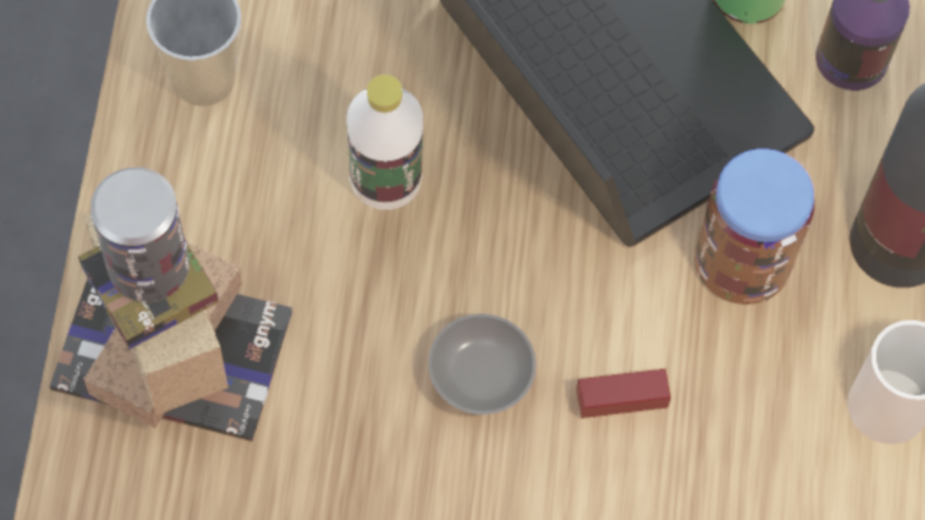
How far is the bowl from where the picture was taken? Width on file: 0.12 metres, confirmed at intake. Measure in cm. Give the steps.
Actual size = 12.0 cm (from the question)
Endpoints: (429, 364), (536, 364)
Size in the image = 536 - 429 = 107 px
Focal length: about 2270 px
Depth = focal length * actual size / size in the image = 2270 * 12.0 / 107 = 254.6 cm
